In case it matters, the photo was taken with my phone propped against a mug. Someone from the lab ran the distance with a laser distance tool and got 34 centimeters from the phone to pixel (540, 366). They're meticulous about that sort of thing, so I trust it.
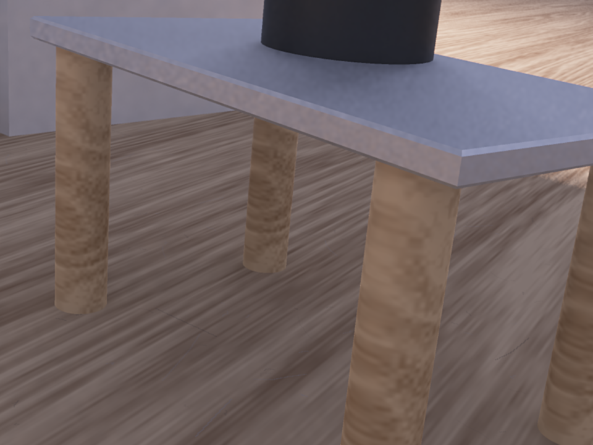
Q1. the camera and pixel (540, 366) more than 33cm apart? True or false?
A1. true

